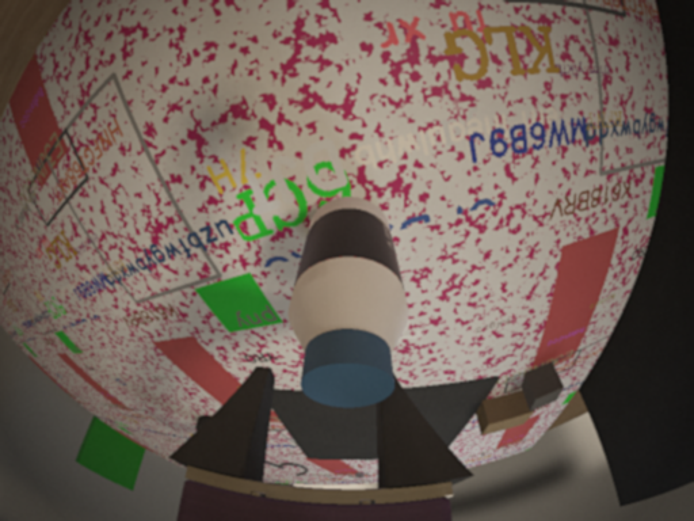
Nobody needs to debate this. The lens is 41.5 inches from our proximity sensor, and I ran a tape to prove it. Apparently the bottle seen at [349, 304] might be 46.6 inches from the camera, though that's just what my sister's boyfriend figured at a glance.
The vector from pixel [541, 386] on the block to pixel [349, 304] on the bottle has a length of 11.5 inches.
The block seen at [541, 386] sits 9.3 inches from the camera.
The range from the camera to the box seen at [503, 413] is 10.6 inches.
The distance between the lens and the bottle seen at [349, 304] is 3.5 inches.
